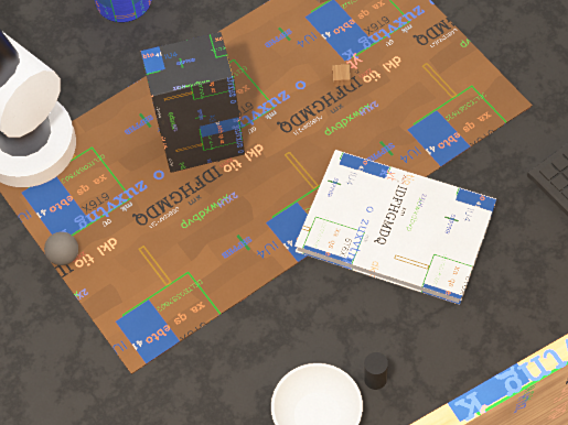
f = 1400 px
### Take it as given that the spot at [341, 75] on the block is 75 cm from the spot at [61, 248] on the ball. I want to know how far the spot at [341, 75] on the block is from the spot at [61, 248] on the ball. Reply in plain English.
A straight line from the spot at [341, 75] on the block to the spot at [61, 248] on the ball would be 75 cm long.

